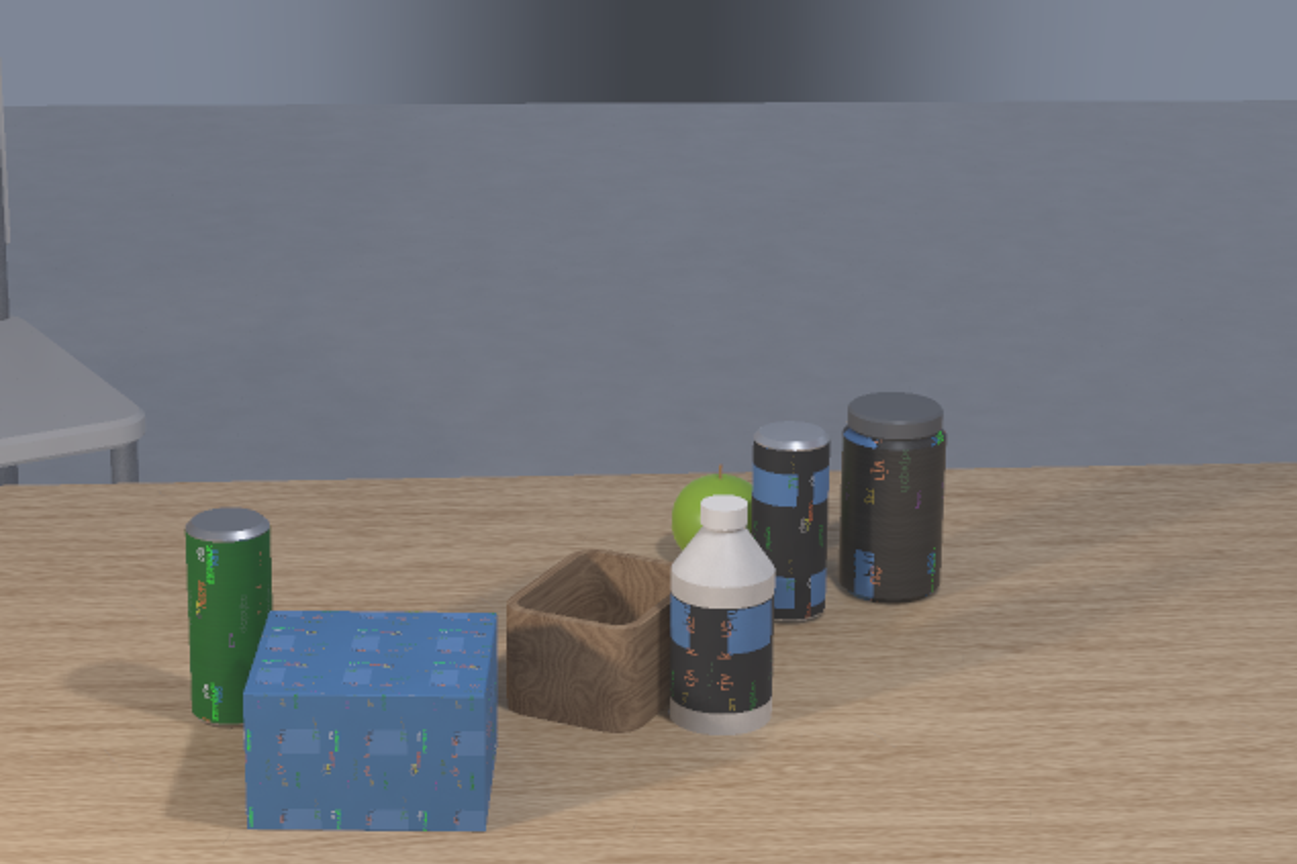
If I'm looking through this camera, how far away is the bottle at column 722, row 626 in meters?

About 2.07 m

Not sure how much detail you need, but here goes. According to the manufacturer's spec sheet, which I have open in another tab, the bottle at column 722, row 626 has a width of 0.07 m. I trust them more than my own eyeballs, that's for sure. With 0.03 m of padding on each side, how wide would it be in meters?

0.13 m

